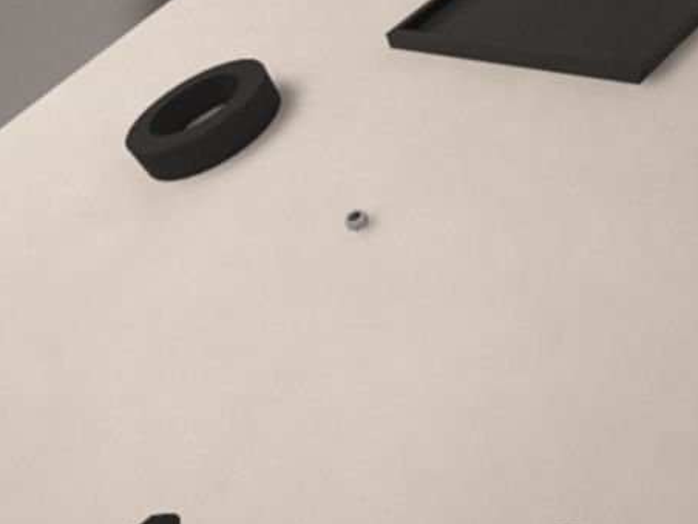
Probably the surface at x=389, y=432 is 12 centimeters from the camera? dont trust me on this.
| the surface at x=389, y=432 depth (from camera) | 16.4 centimeters. |
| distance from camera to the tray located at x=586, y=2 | 29.1 centimeters. |
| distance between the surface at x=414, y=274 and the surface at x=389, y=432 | 6.7 centimeters. |
